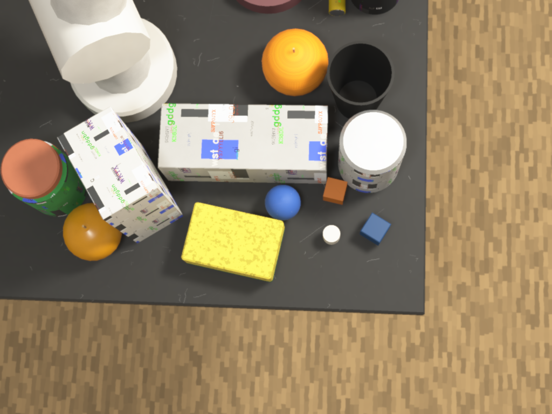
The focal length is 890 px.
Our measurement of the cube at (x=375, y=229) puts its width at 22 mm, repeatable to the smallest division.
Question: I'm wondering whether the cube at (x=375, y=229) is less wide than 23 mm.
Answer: yes

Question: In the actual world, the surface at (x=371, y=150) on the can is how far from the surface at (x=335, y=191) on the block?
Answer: 84 mm

